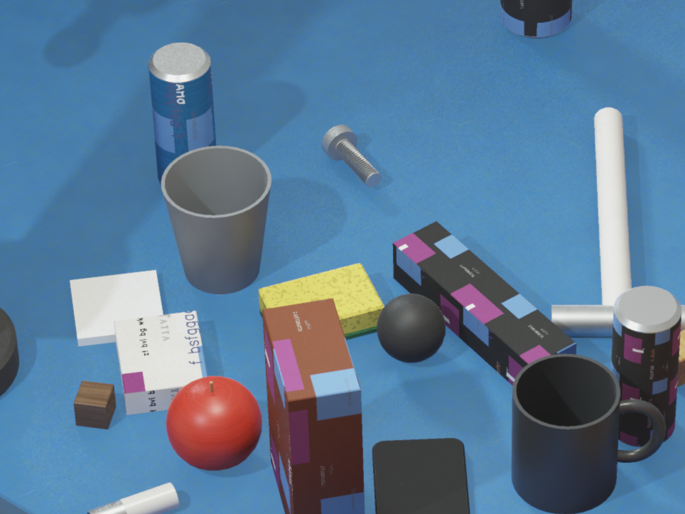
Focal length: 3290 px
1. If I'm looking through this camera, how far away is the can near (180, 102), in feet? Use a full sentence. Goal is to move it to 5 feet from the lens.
Relative to the camera, the can near (180, 102) sits at a depth of 9.2 feet.
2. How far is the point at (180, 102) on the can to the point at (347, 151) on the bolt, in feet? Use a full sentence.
The point at (180, 102) on the can and the point at (347, 151) on the bolt are 0.6 feet apart.
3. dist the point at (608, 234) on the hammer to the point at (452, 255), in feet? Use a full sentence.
The segment joining the point at (608, 234) on the hammer and the point at (452, 255) has a length of 0.5 feet.
